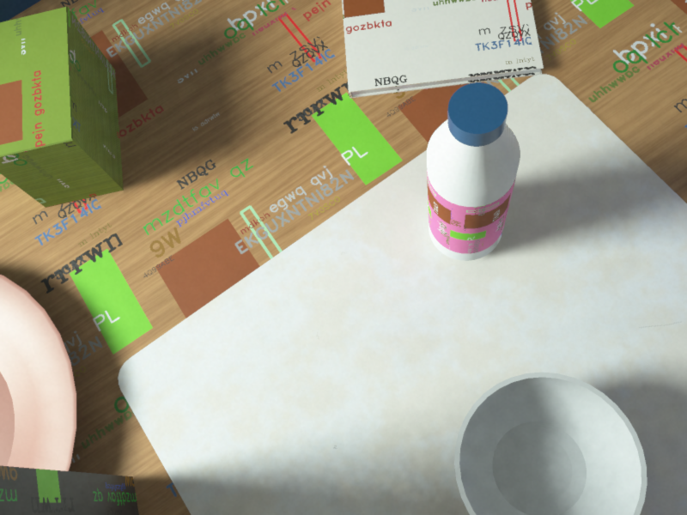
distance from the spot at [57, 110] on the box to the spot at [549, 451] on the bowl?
Roughly 40.1 centimeters.

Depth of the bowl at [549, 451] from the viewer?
Its depth is about 43.4 centimeters.

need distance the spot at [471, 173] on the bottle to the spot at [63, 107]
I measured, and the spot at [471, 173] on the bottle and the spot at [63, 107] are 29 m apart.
It looks closer to 29 centimeters, so I'd double-check that 29 m.

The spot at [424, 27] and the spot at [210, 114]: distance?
The distance is about 18.6 centimeters.

